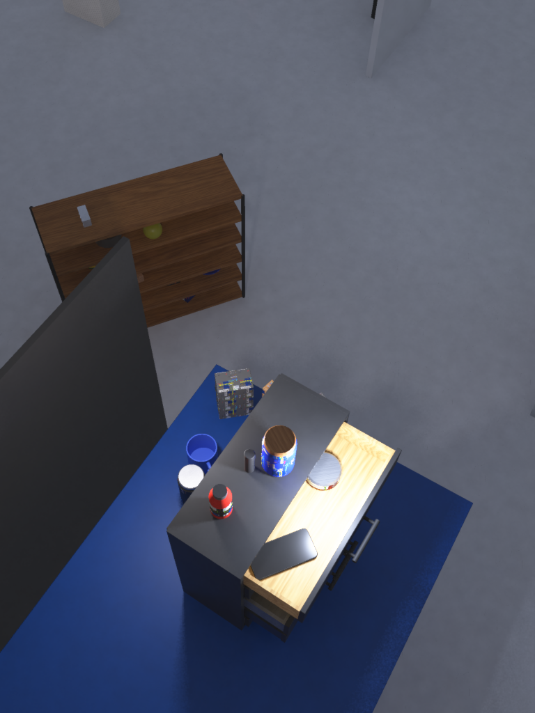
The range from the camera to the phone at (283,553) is 5.4 ft.
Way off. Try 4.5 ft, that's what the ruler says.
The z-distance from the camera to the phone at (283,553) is 4.5 ft.
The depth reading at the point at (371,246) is 10.2 ft.
